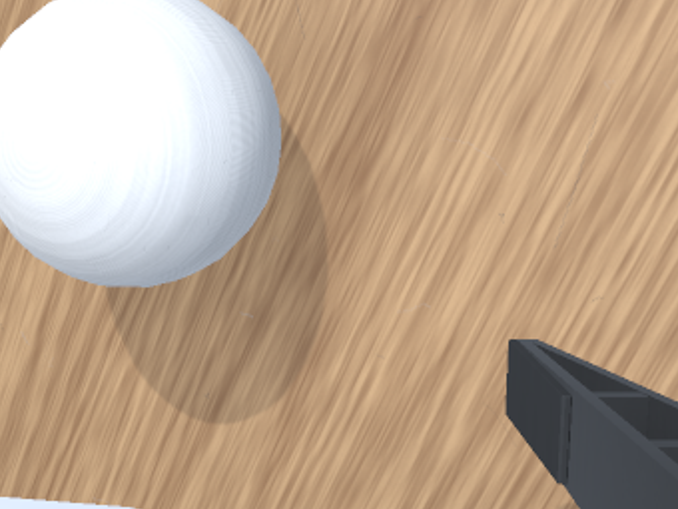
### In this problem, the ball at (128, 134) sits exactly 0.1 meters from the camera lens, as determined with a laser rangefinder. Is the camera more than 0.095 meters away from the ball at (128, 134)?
Yep

